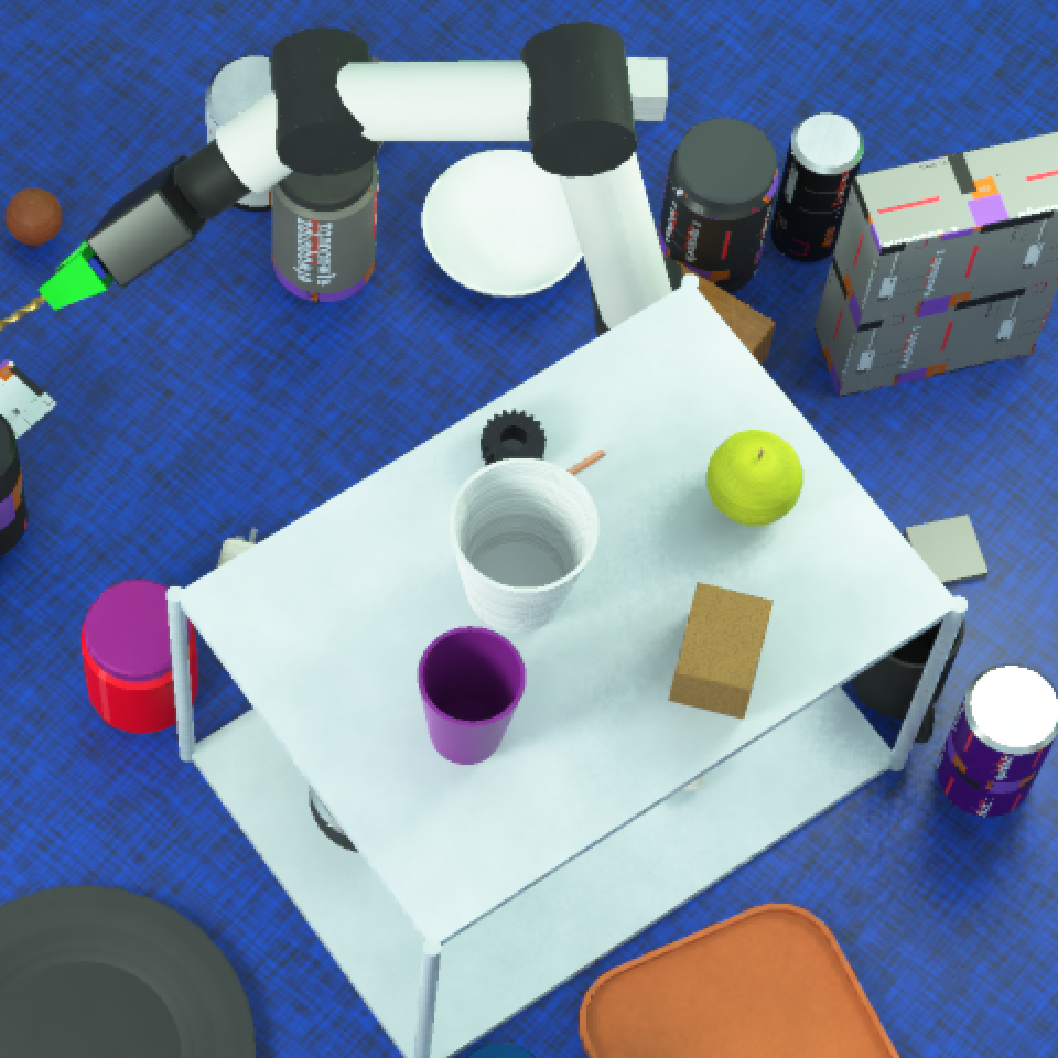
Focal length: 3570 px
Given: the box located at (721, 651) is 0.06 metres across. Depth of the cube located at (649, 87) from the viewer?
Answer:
3.54 metres
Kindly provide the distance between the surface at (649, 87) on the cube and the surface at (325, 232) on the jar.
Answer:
0.4 metres
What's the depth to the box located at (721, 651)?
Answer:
2.88 metres
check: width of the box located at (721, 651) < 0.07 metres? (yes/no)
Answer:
yes
